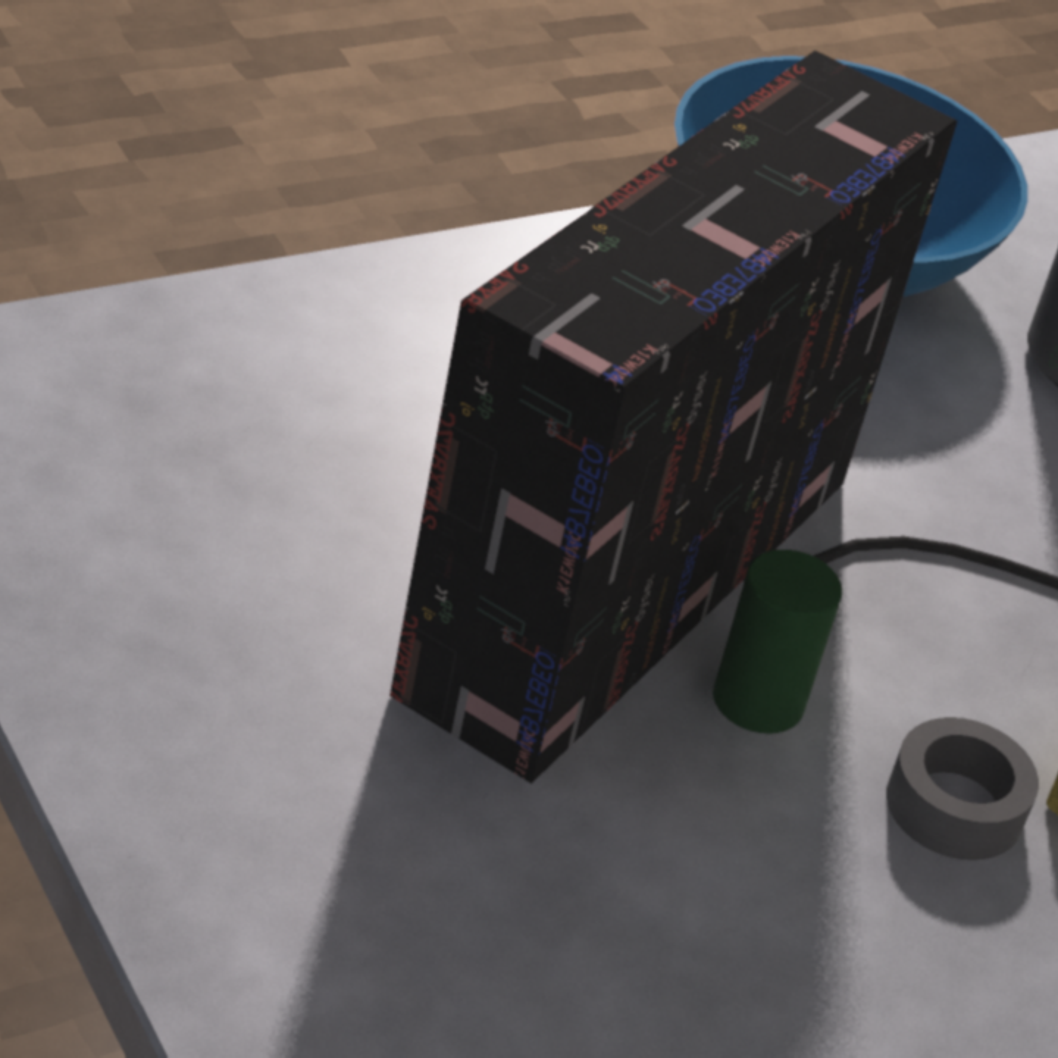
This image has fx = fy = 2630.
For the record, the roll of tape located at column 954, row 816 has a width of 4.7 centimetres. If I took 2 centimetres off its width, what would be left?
It works out to 2.7 centimetres.

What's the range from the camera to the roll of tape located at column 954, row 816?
The roll of tape located at column 954, row 816 has a depth from the camera of 86.6 centimetres.

